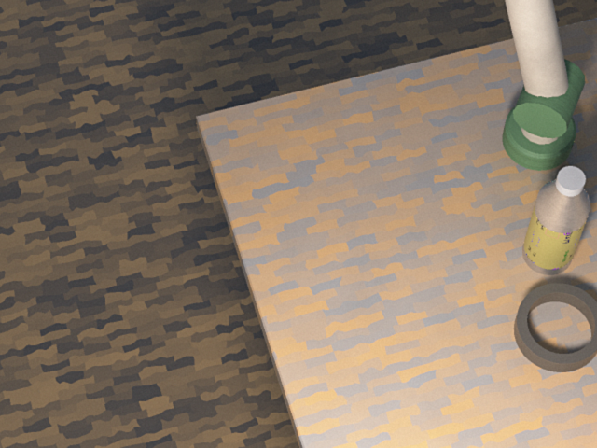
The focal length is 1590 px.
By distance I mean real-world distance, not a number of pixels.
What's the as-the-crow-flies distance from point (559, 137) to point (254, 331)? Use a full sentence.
A straight line from point (559, 137) to point (254, 331) would be 0.77 m long.
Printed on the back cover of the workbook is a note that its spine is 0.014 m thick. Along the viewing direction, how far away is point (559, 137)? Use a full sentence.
Along the camera's viewing axis, point (559, 137) is 1.88 m out.
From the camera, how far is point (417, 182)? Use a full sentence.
Point (417, 182) sits 1.89 m from the camera.
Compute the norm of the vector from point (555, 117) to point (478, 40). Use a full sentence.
A straight line from point (555, 117) to point (478, 40) would be 0.99 m long.
